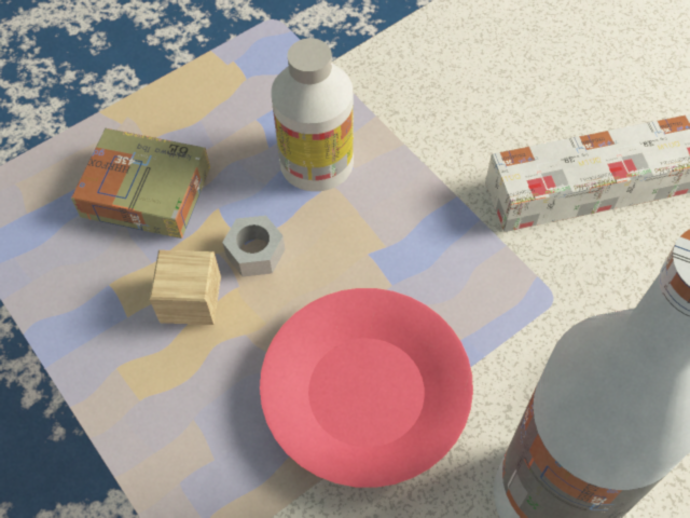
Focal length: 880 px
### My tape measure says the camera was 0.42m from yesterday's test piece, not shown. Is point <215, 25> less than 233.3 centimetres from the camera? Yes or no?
Yes

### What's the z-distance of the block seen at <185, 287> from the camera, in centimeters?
About 60.3 centimetres

